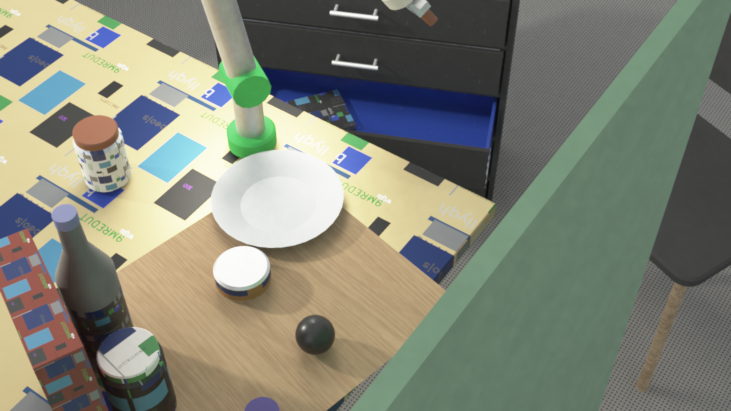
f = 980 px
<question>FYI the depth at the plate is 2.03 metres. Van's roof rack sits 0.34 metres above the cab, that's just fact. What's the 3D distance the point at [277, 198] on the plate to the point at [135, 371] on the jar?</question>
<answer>0.58 metres</answer>
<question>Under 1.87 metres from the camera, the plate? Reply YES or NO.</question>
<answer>NO</answer>
